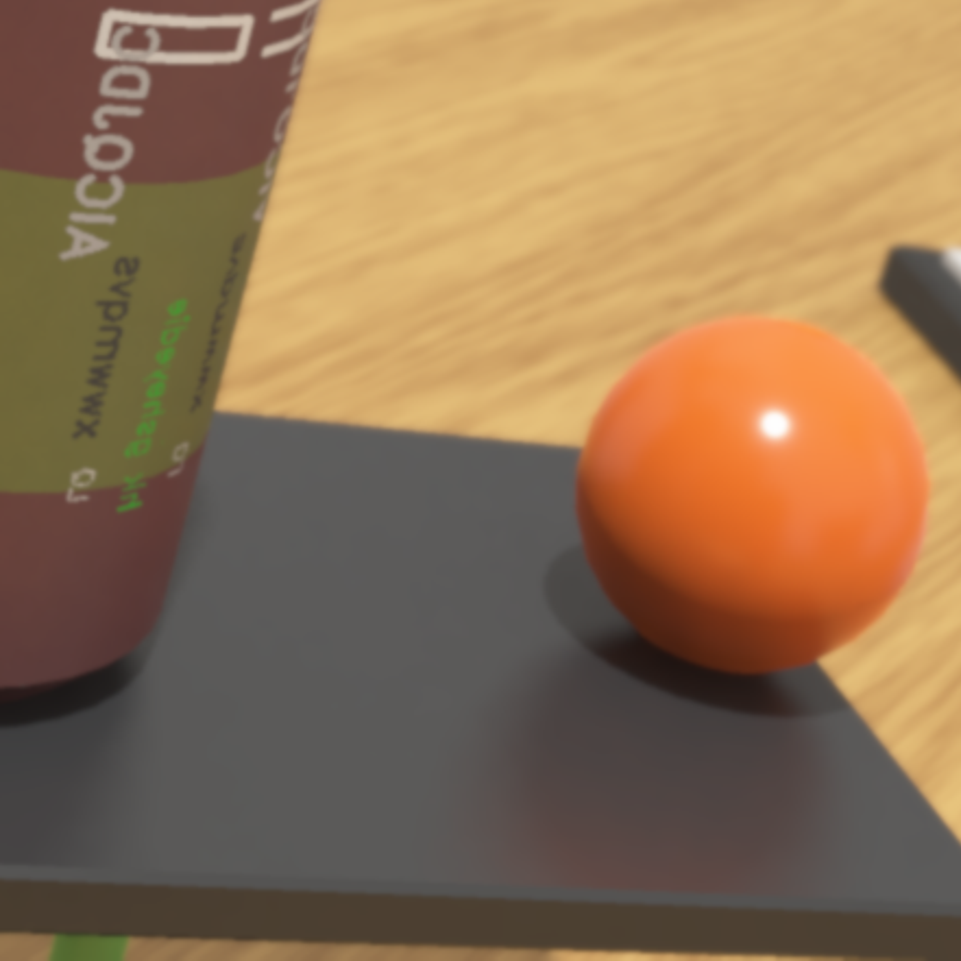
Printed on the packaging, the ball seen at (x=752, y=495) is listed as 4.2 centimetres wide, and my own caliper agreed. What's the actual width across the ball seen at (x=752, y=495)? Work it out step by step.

True size = 4.2 cm (as stated)
There's nothing to calculate: the width is 4.2 cm.
